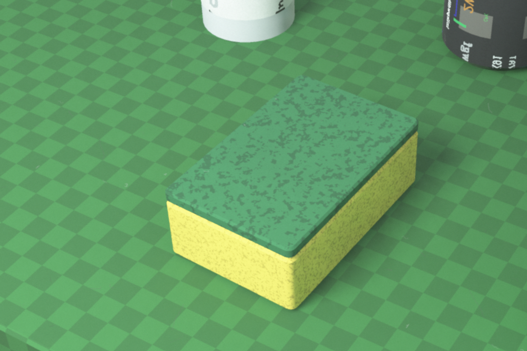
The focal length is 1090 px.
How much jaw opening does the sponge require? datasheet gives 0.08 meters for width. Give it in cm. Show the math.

Actual size ≈ 8.0 cm (your figure)
No estimate is needed, so the answer is 8.0 cm.
